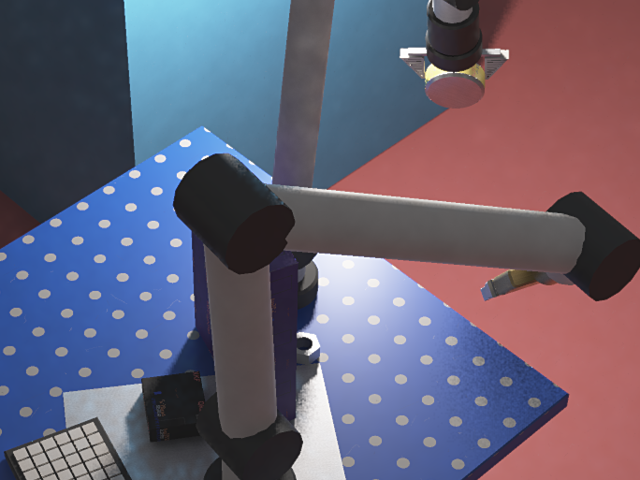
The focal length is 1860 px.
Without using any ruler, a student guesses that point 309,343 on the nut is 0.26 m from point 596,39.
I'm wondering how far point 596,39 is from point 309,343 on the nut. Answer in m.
1.75

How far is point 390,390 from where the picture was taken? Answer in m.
2.49

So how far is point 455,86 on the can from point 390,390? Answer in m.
0.45

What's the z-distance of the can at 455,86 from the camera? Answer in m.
2.63

